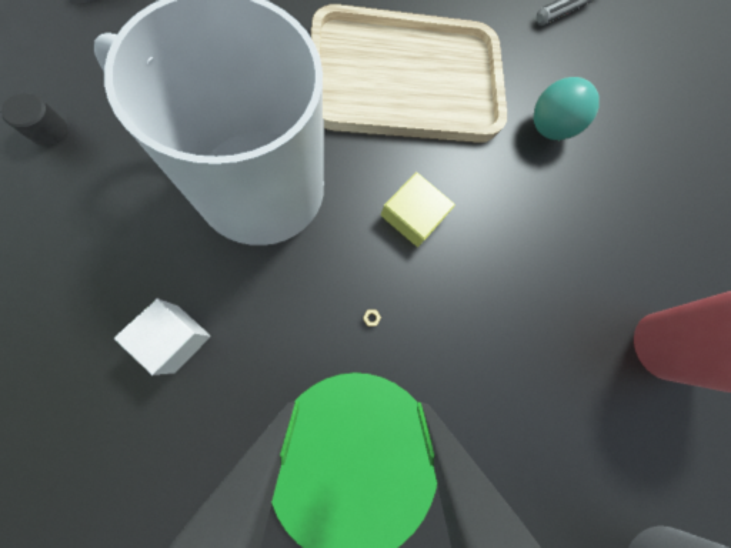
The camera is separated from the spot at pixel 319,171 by 19.9 cm.
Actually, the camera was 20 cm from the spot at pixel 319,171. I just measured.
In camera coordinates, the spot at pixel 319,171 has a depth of 20 cm.
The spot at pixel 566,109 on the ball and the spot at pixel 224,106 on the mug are 23.5 cm apart.
